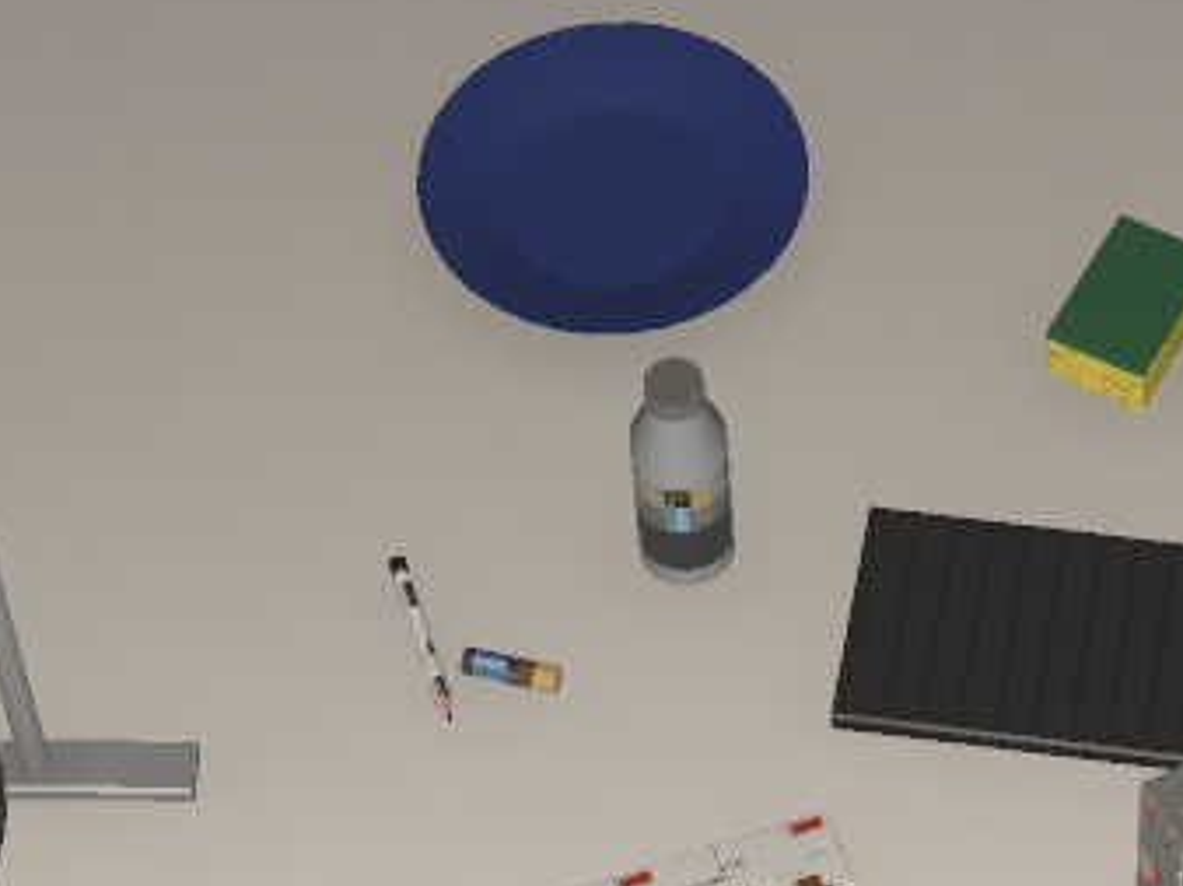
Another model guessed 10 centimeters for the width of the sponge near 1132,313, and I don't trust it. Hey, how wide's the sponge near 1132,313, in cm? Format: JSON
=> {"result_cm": 6}
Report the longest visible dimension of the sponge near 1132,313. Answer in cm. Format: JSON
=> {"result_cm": 9}
